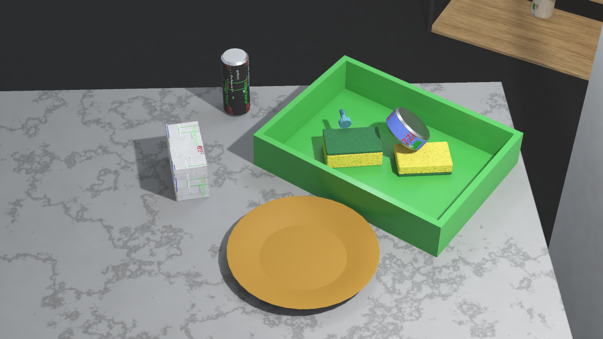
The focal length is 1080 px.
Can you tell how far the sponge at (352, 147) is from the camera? 2 metres
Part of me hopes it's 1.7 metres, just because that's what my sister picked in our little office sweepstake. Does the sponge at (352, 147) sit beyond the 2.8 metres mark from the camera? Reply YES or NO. NO
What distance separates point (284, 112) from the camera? 2 metres
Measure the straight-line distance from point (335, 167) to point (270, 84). 1.4 metres
